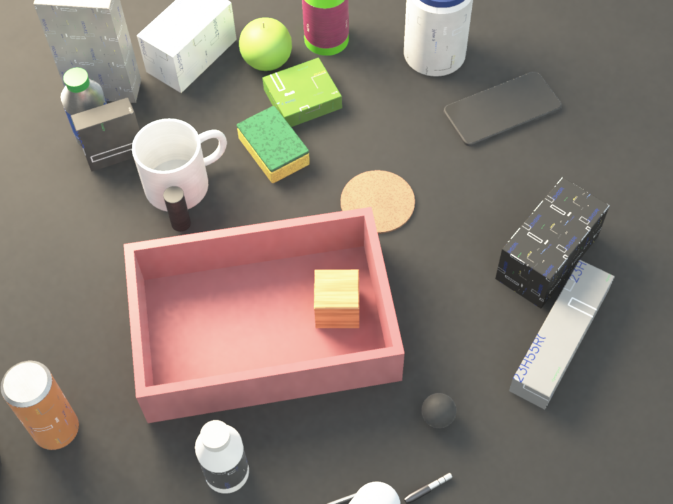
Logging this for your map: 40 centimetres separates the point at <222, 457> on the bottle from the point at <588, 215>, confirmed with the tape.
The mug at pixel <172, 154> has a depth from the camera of 107 centimetres.
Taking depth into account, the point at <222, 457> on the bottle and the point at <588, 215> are 40 centimetres apart.
